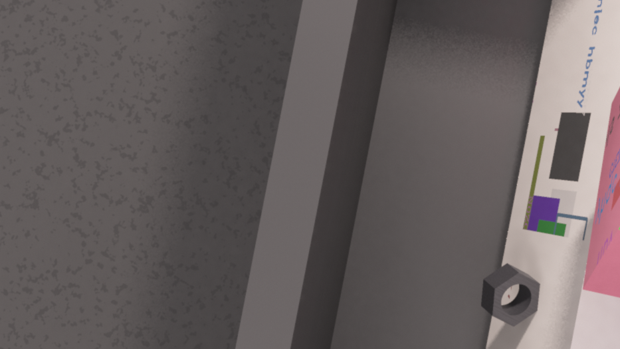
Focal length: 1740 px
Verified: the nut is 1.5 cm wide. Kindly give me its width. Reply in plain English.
1.5 cm wide.
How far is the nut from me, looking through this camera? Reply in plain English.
41.4 cm from the camera.
